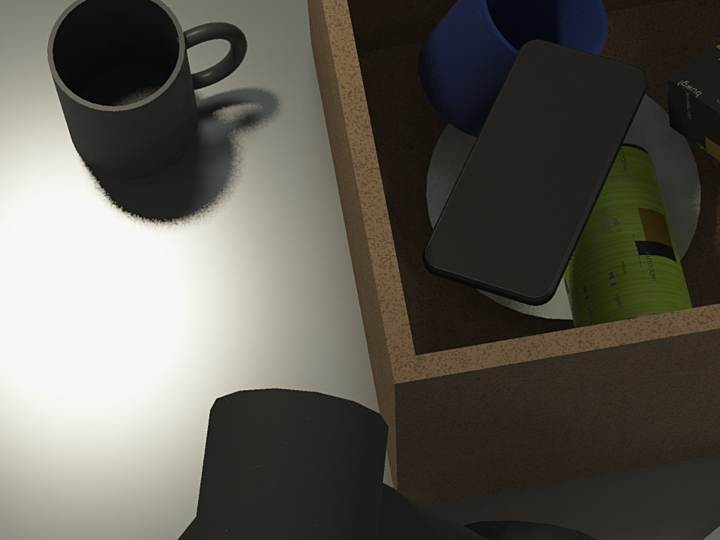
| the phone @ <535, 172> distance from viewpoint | 52.5 inches. |
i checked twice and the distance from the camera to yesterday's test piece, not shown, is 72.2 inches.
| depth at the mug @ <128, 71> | 61 inches. |
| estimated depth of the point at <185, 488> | 57.3 inches. |
